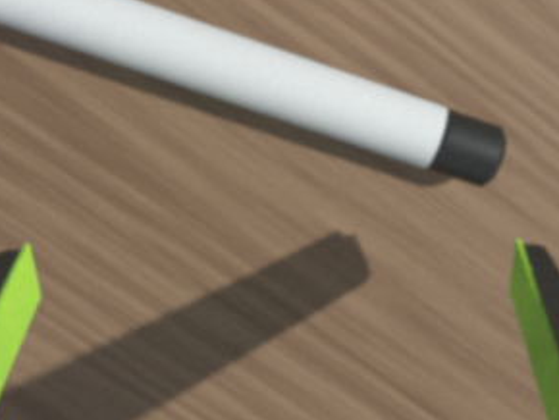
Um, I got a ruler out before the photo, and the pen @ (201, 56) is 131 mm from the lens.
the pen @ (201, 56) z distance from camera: 131 mm
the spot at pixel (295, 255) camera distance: 152 mm
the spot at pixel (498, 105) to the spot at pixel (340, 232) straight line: 35 mm
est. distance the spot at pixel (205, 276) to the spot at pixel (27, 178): 35 mm
